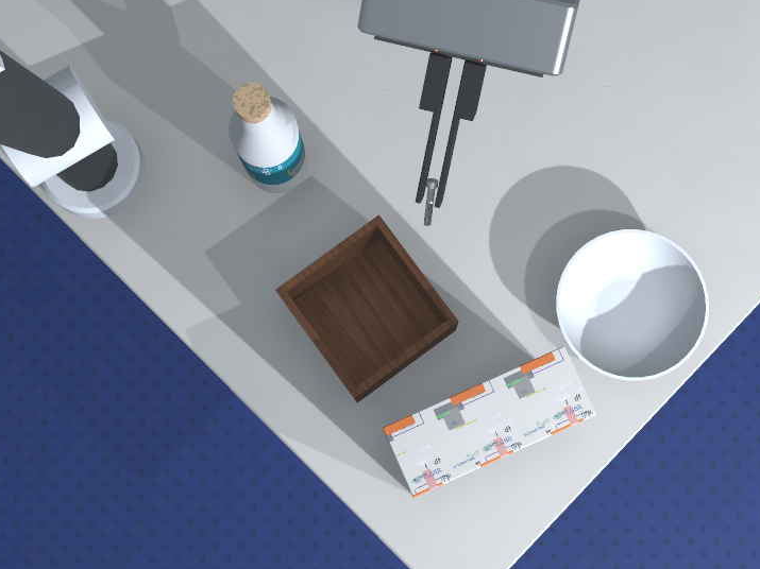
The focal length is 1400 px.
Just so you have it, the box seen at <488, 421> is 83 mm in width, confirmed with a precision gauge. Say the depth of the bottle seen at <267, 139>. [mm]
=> 1629
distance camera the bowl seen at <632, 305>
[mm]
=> 1820
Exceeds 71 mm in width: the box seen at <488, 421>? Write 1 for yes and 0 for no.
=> 1
